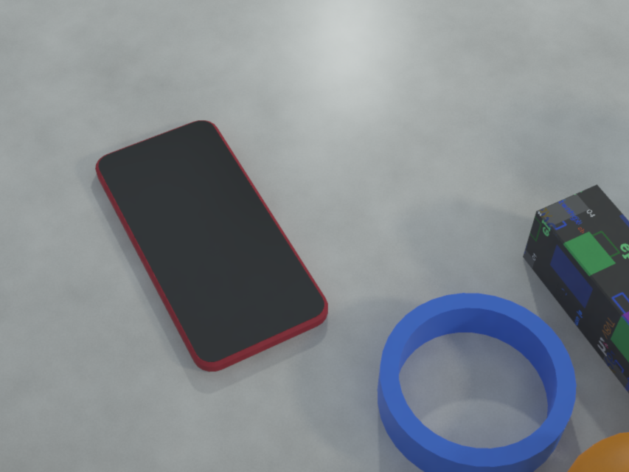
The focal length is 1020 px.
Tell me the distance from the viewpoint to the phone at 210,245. Maybe 55.6 cm.
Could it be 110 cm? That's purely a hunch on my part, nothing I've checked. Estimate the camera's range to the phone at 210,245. 55.6 cm or so.
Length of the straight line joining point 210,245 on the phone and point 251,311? Around 4.8 cm.
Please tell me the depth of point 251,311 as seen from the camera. I'd say 53.1 cm.
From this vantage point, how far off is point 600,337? I'd say 51.7 cm.
